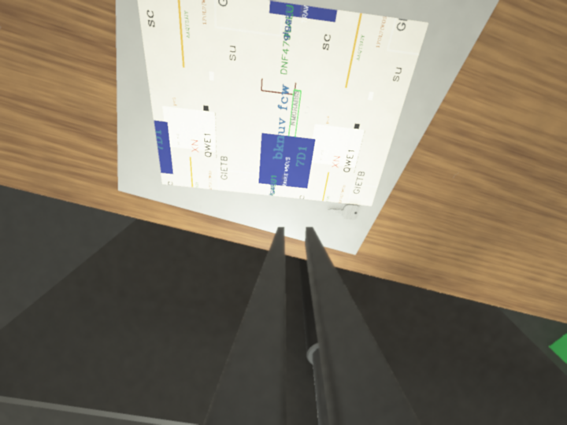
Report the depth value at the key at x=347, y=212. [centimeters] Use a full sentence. Relative to the camera, the key at x=347, y=212 sits at a depth of 33.2 cm.
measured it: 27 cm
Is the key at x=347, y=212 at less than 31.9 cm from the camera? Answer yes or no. Yes
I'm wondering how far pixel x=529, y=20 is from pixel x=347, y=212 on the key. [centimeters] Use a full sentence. Going straight from pixel x=347, y=212 on the key to pixel x=529, y=20 covers 22.1 cm.
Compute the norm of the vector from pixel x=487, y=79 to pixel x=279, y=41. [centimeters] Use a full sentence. The distance from pixel x=487, y=79 to pixel x=279, y=41 is 19.5 cm.
